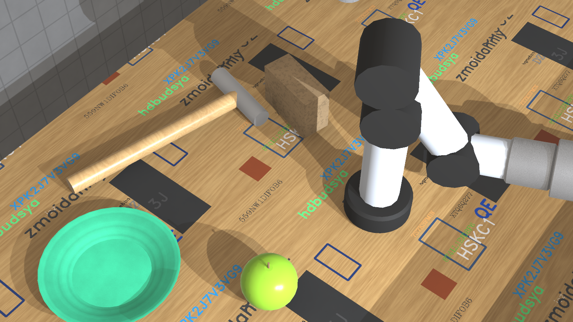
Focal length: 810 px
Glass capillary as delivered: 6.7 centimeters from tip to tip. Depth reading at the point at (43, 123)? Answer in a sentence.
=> The z-distance from the camera to the point at (43, 123) is 140.7 centimeters.
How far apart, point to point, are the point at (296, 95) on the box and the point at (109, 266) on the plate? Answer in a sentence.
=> Between the point at (296, 95) on the box and the point at (109, 266) on the plate, the distance is 33.6 centimeters.
